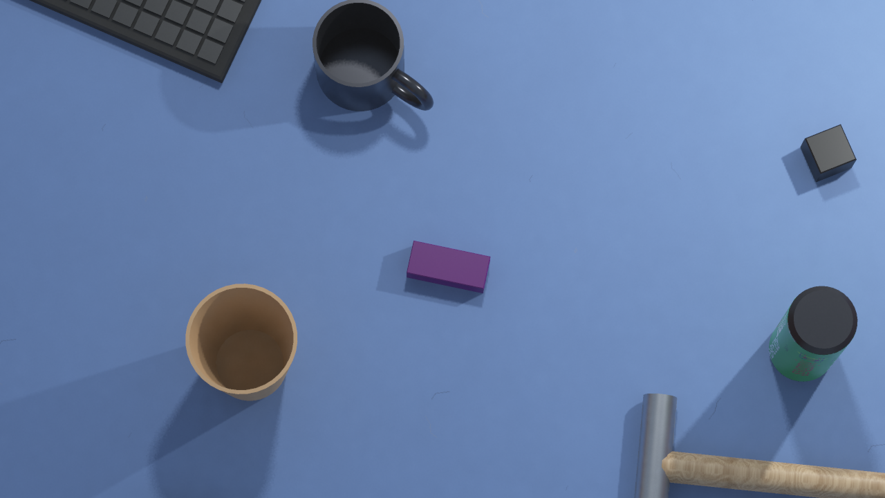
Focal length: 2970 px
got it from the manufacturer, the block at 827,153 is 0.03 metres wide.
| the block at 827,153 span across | 0.03 metres |
